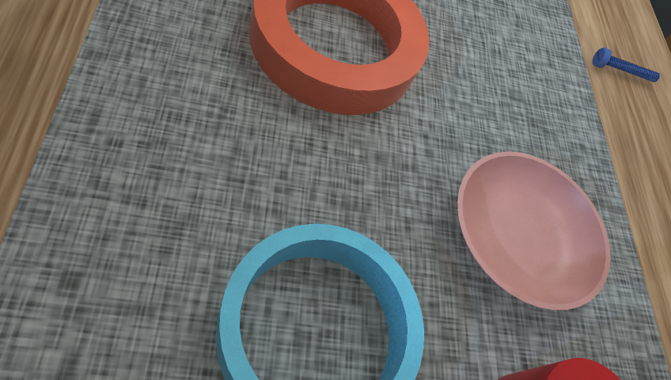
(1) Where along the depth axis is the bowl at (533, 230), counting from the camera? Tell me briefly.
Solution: It's about 11.7 in away.
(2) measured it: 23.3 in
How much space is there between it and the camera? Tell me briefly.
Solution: It's 23.3 in away.
